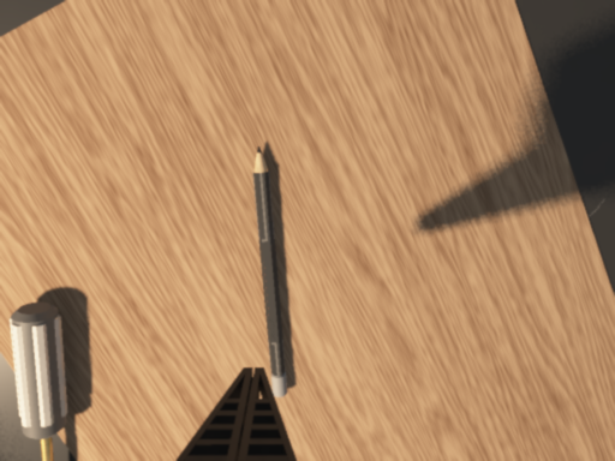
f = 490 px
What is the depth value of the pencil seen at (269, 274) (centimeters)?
24.4 centimetres
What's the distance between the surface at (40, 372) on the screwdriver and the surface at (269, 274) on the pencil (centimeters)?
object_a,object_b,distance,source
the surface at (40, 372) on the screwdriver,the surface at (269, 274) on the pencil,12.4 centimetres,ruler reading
12.4 centimetres
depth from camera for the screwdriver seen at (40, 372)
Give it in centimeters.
24.5 centimetres
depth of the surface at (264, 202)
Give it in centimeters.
23.4 centimetres
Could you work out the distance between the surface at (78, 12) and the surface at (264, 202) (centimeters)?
11.8 centimetres
